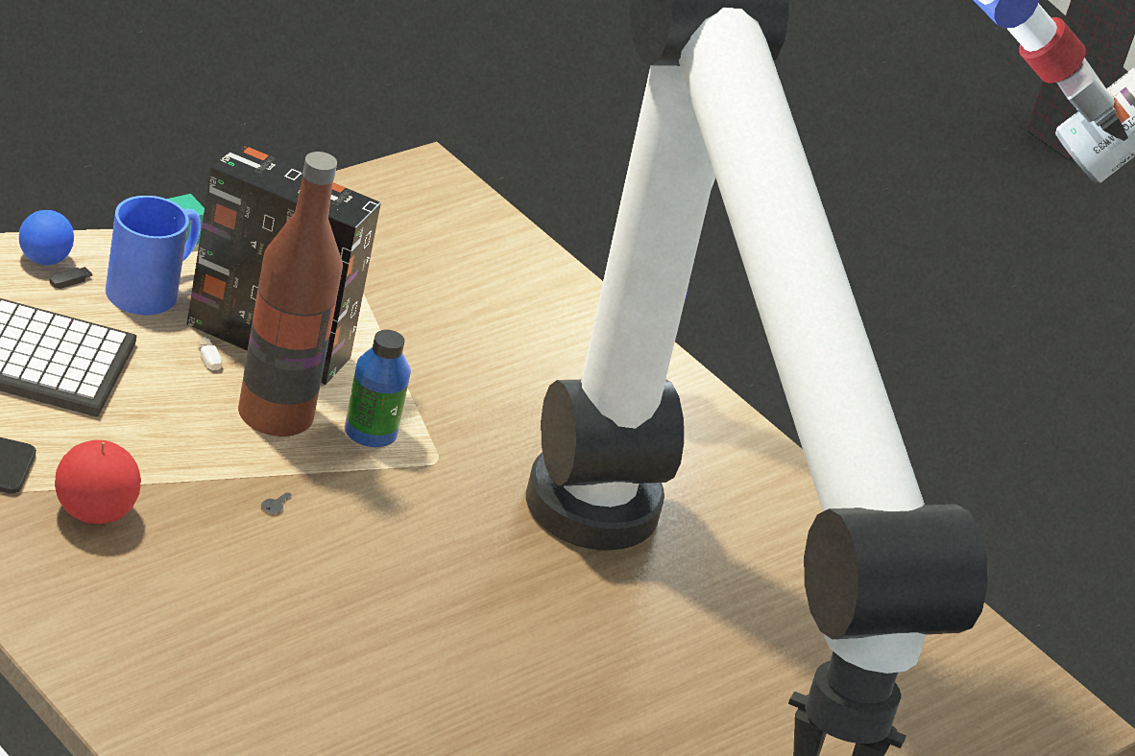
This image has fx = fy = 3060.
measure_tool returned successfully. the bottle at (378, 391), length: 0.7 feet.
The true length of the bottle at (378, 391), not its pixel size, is 0.7 feet.
